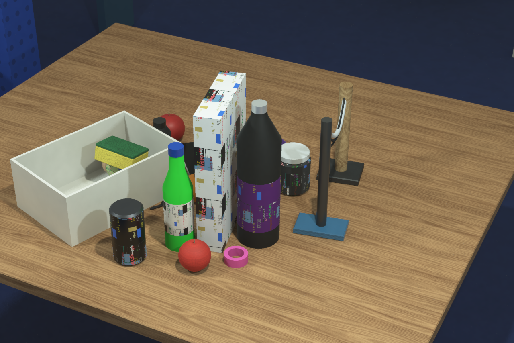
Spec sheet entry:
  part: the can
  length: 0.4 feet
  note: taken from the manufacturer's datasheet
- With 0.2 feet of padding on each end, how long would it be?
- 0.8 feet
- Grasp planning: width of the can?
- roughly 0.2 feet
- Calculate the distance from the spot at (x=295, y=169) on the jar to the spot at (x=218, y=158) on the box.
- roughly 0.9 feet
